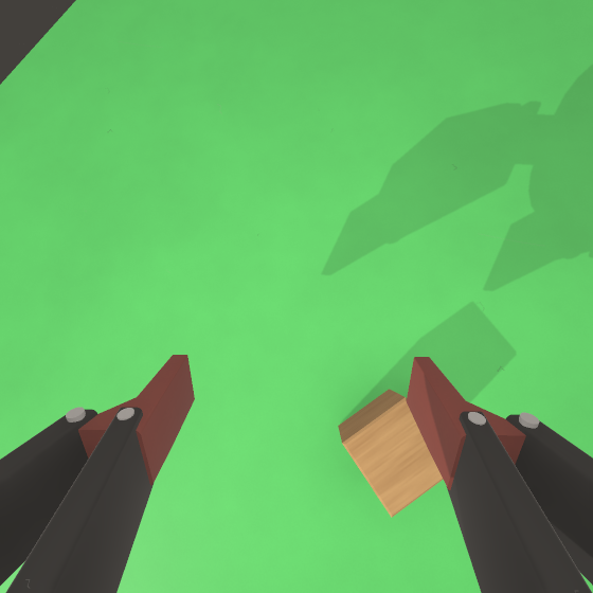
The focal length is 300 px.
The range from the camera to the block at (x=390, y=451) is 131 millimeters.
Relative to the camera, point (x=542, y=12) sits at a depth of 207 millimeters.
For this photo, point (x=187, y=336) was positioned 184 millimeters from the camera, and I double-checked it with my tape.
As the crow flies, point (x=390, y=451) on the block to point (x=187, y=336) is 128 millimeters.
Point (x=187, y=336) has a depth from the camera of 184 millimeters.
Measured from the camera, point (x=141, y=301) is 191 millimeters away.
